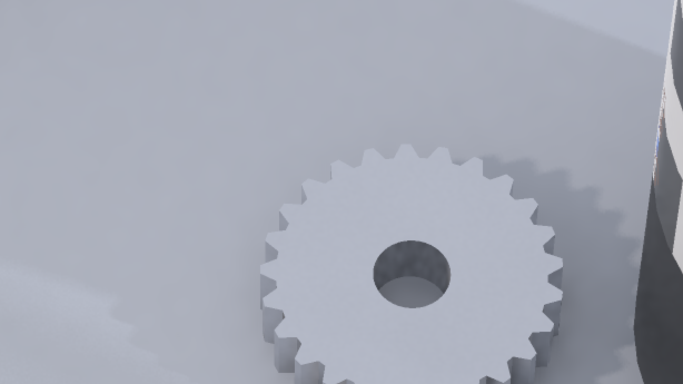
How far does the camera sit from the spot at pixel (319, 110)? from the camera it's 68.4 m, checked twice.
About 68.4 cm, going by the photo. Is 68.4 m a typo?
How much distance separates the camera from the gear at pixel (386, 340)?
~65.5 cm
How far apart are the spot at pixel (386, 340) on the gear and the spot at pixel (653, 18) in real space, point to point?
~6.9 cm
